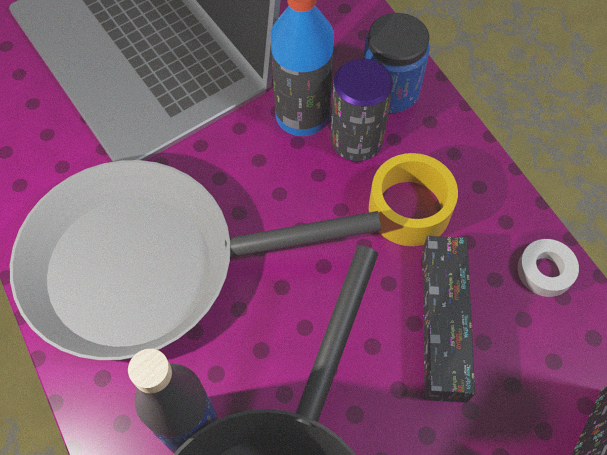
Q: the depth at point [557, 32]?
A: 2.027 m
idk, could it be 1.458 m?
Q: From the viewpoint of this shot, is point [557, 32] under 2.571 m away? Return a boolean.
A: True
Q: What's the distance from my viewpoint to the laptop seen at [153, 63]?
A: 0.95 m
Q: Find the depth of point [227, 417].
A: 0.644 m
